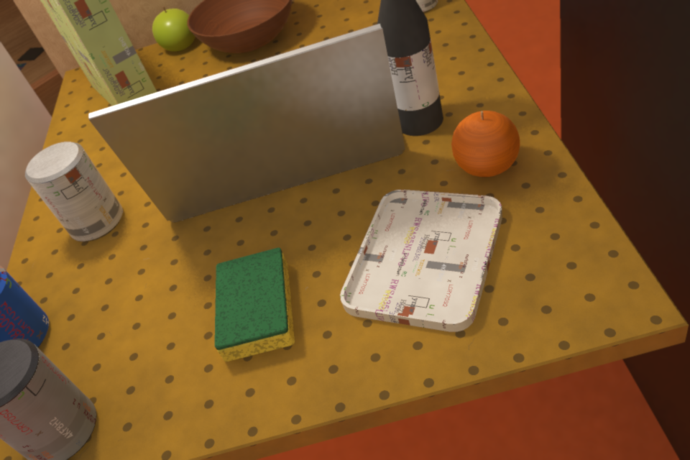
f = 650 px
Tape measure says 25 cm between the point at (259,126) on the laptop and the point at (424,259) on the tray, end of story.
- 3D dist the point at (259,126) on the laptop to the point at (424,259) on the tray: 25 cm.
